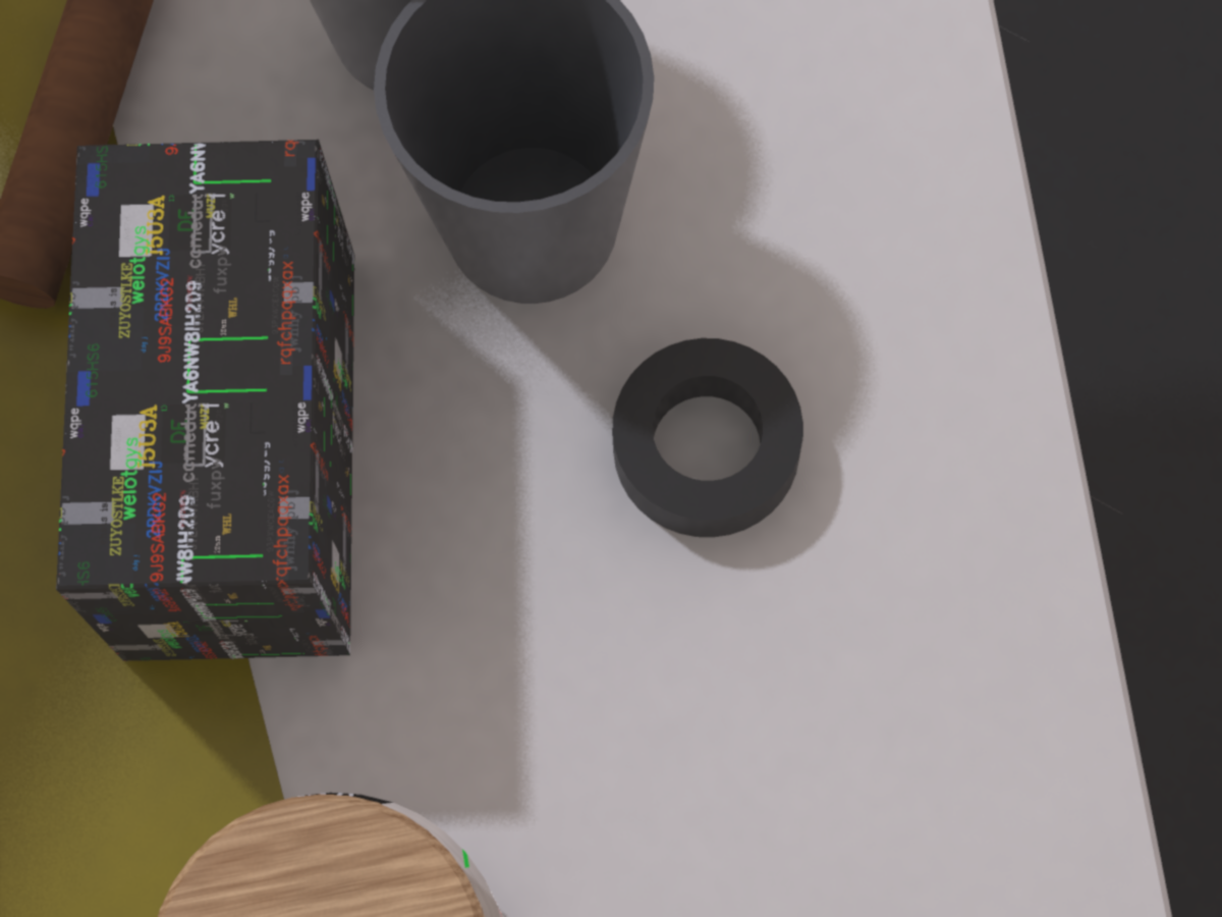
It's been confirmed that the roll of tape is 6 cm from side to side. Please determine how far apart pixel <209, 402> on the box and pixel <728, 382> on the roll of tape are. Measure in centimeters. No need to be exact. 17 cm
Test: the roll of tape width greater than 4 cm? Yes
